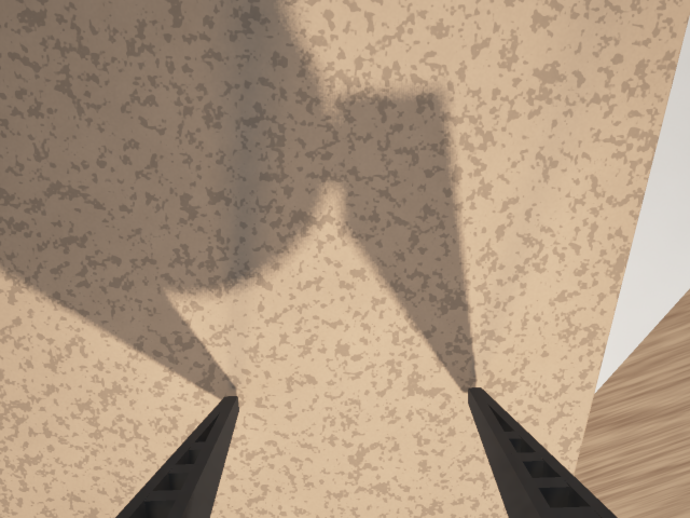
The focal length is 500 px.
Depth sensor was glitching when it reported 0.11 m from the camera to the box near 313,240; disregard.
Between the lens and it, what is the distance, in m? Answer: 0.12
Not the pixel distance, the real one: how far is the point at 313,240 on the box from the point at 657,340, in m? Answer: 0.15
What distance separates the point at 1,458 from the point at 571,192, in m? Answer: 0.17
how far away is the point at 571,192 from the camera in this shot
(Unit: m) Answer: 0.12
